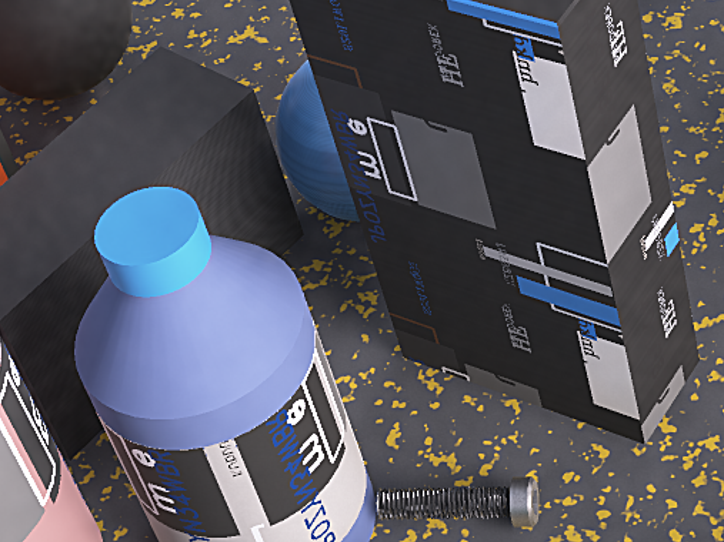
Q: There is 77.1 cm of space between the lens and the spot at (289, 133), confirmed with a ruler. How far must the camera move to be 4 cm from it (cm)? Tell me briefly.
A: That would be 73.1 cm.
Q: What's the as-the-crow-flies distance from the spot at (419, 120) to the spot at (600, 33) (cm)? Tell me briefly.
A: Straight line: 6.9 cm.
